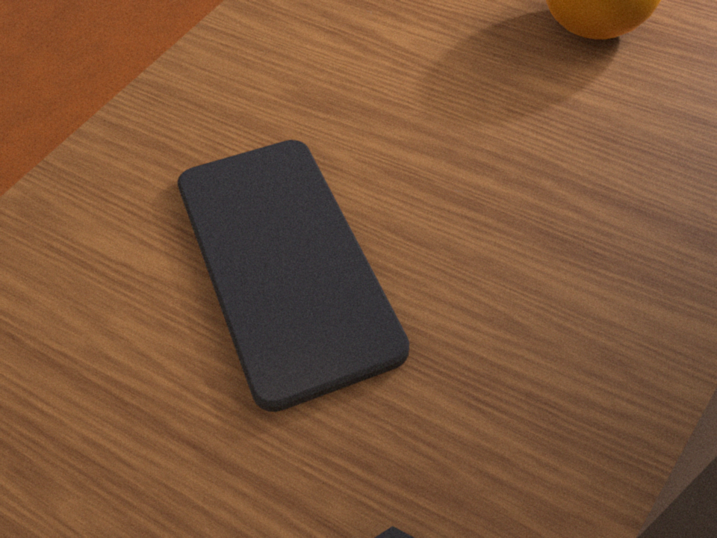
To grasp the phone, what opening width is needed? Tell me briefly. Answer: About 7.4 cm.
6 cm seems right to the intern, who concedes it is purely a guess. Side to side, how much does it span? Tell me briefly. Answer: It's about 7.4 cm across.
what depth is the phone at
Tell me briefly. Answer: Depth: 35.2 cm.
